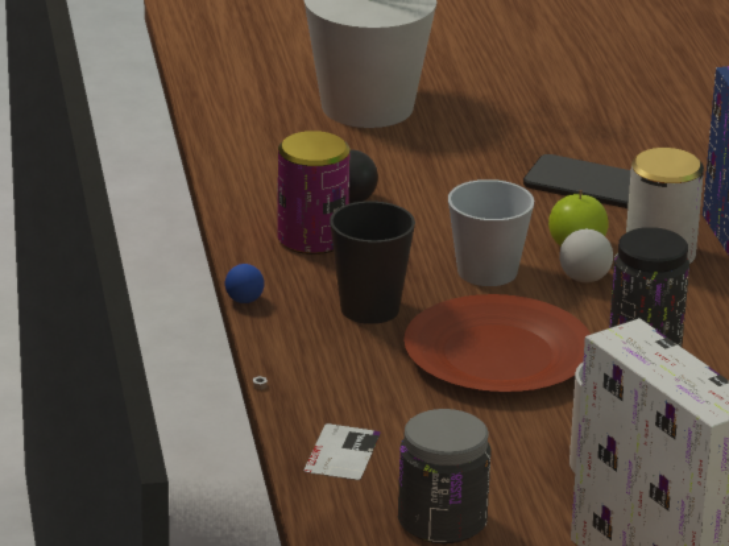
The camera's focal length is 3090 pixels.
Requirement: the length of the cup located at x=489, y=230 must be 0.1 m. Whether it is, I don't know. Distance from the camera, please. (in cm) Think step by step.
Actual span ≈ 11.3 cm
Opposite edges: (491, 180), (491, 285)
Span in the image = 285 - 180 = 105 px
Depth = focal length * actual span / span in the image = 3090 * 11.3 / 105 = 332.5 cm
